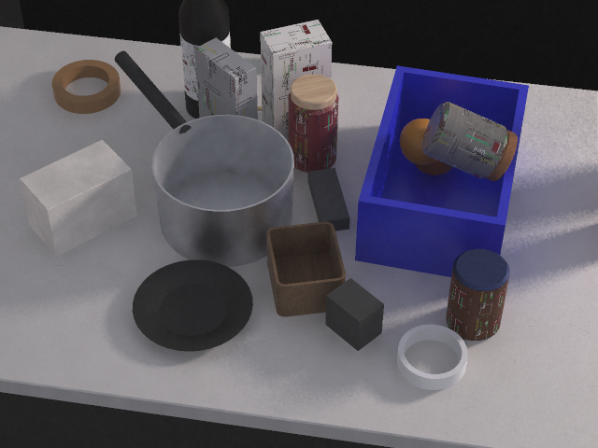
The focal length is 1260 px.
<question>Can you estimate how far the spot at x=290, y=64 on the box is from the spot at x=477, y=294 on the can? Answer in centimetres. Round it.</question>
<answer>47 cm</answer>
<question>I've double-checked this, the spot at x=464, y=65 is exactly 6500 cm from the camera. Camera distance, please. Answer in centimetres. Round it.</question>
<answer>That 6500 cm doesn't fit this picture. I'd estimate 245 cm.</answer>
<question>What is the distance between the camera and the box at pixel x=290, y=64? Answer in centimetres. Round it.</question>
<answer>187 cm</answer>
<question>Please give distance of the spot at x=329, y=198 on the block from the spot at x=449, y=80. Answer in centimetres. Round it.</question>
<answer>26 cm</answer>
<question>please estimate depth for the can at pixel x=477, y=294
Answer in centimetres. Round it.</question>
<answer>162 cm</answer>
